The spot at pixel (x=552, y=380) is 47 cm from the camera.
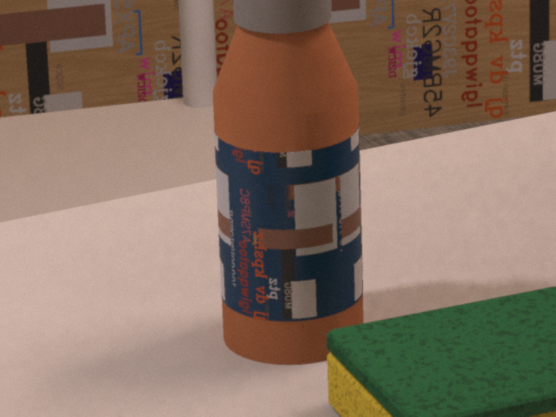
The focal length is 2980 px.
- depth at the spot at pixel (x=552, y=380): 47 cm
